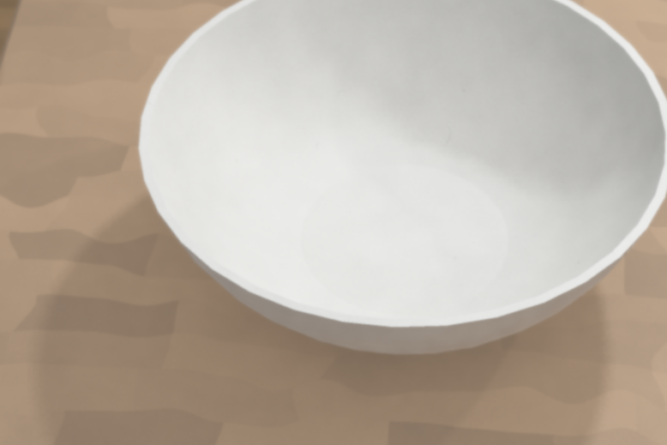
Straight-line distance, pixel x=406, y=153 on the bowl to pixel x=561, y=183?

About 61 mm

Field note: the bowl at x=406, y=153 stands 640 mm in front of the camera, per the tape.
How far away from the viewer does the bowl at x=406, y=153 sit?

640 mm

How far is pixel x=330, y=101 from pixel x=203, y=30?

About 60 mm

